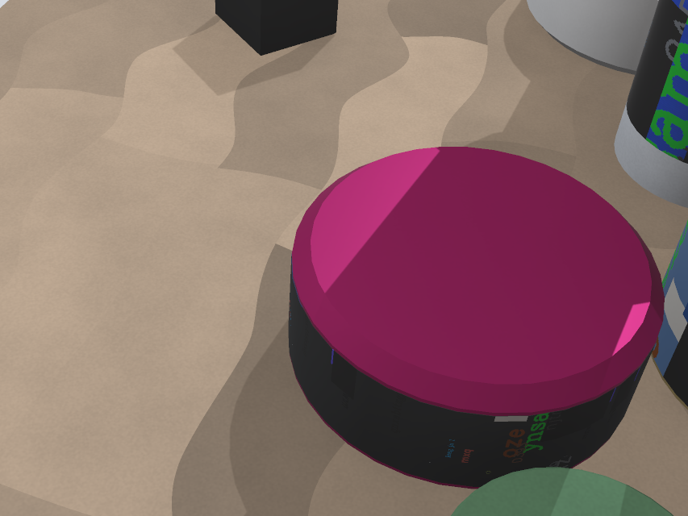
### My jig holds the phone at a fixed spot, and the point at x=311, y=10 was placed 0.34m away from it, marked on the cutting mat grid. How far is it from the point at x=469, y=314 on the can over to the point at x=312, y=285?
0.034m.

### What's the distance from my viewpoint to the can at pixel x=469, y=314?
0.21m.

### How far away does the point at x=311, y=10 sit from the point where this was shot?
0.34m.

